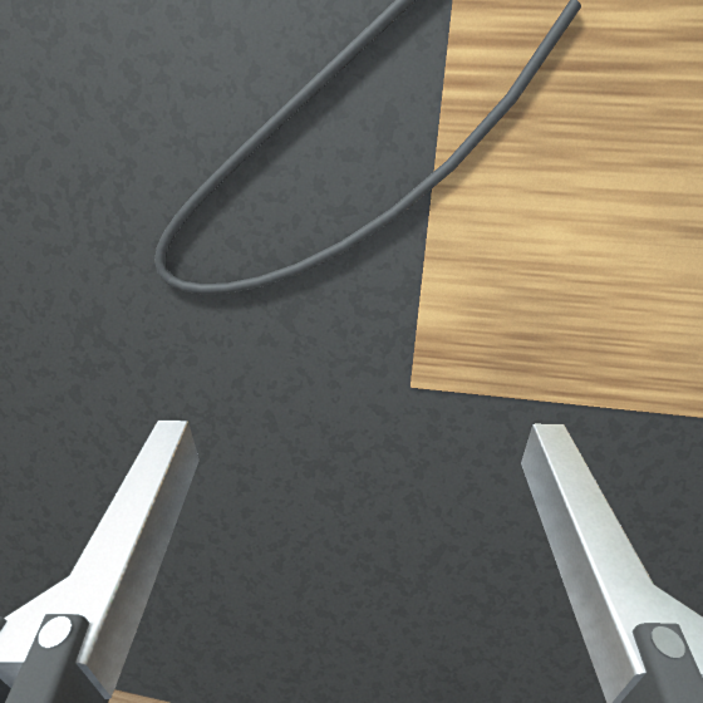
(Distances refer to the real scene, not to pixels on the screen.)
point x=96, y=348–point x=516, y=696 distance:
30.8 centimeters
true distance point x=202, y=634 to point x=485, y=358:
24.1 centimeters
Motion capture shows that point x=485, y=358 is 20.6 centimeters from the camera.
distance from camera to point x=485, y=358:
20.6 centimeters
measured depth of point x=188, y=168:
19.9 centimeters
